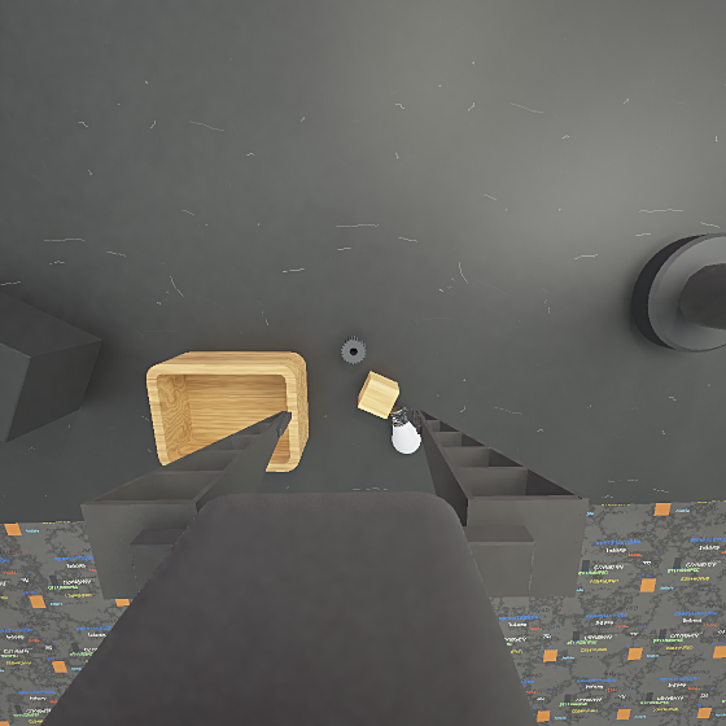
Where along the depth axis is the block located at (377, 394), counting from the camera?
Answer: 0.274 m
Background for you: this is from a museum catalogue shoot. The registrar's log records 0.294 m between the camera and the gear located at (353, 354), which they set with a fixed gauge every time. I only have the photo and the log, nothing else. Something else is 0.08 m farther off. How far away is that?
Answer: 0.374 m
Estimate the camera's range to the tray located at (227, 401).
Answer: 0.317 m
